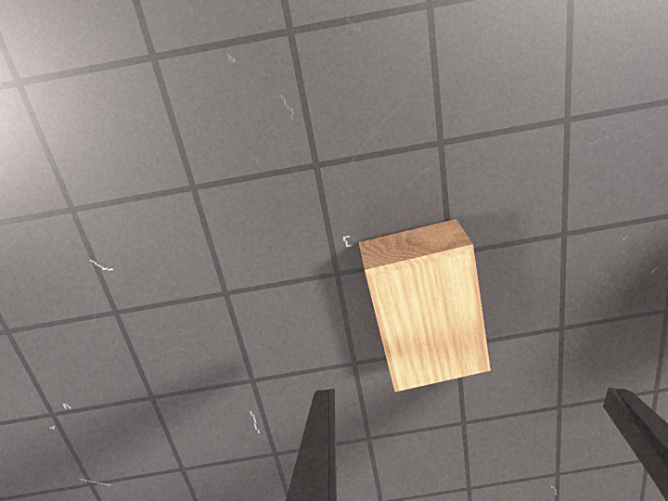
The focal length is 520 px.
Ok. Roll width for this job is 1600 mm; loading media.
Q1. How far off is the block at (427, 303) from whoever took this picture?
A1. The depth is 128 mm.

